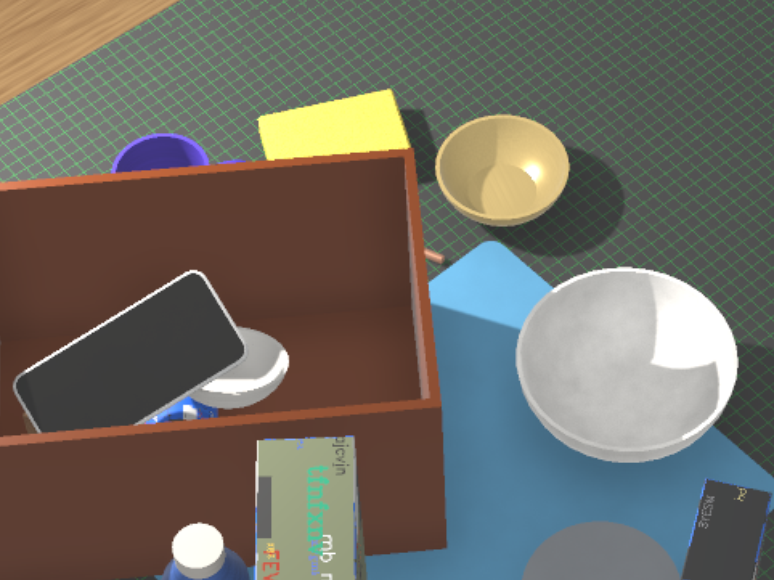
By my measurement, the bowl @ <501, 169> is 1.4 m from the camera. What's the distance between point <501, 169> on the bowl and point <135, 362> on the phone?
Roughly 0.27 m.
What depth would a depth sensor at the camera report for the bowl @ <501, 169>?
1.4 m.
